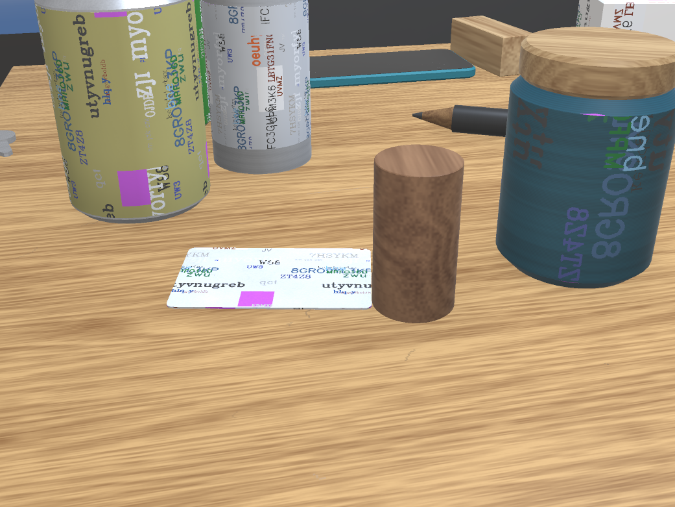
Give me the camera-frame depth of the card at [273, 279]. around 35.2 cm
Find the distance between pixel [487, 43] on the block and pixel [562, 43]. around 34.6 cm
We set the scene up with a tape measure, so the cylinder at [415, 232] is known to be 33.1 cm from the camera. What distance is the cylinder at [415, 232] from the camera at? 33.1 cm
